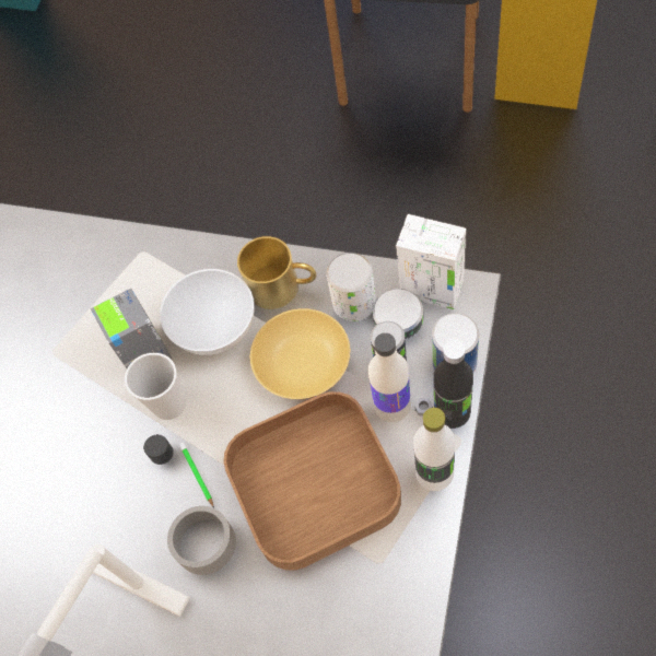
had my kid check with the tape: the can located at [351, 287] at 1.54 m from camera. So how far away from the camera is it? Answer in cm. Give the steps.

Distance = 154.0 cm (from the question)
No estimate is needed, so the answer is 154.0 cm.
